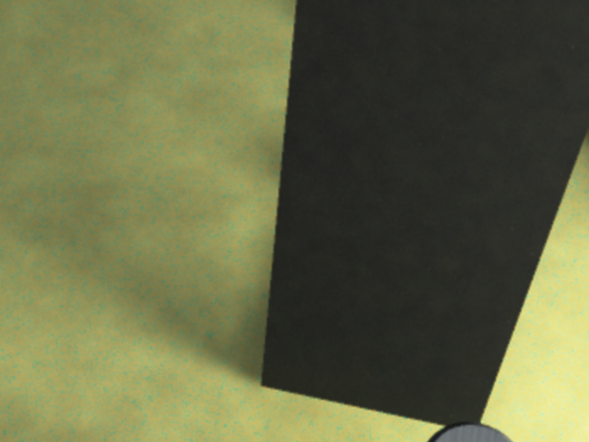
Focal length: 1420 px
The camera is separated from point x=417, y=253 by 35.2 inches.
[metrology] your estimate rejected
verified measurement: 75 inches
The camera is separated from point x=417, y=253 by 75 inches.
